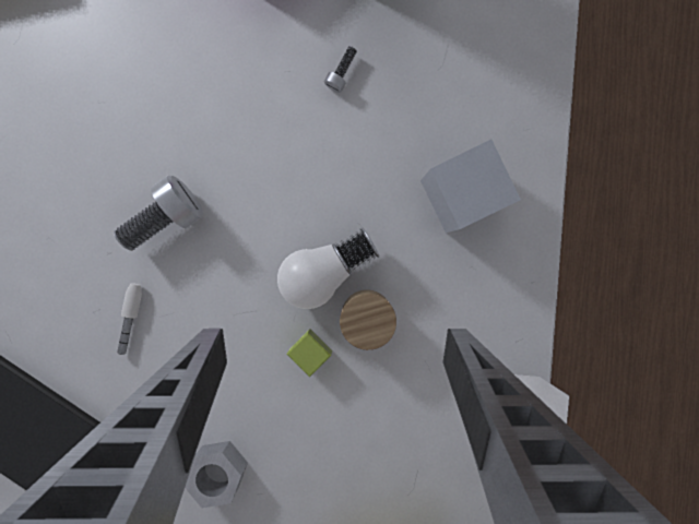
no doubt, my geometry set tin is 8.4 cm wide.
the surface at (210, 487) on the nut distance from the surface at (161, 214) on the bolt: 21 cm.
